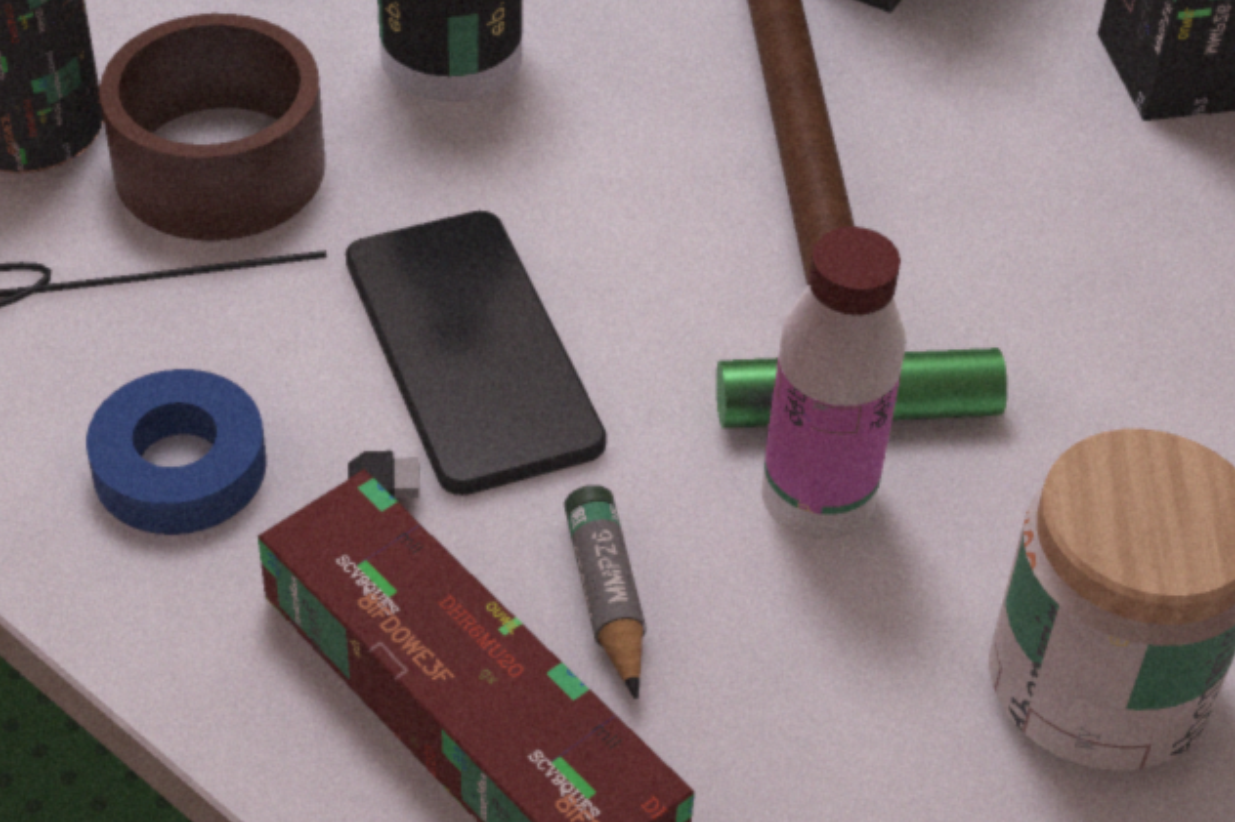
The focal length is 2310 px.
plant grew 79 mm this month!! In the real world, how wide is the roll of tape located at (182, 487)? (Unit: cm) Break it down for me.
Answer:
Depth ≈ 87.0 cm
Opposite edges: (86, 452), (264, 452)
Span in the image = 264 − 86 = 178 px
Physical span = depth × span in the image / focal length = 87.0 × 178 / 2310 = 6.7 cm
